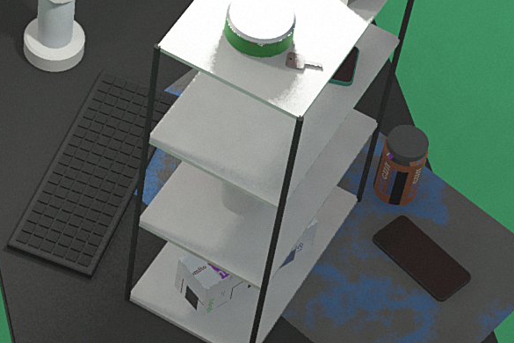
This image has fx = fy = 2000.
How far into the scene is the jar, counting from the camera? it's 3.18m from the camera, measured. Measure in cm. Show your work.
Distance = 318.0 cm, as given
There's nothing to calculate: the depth is 318.0 cm.
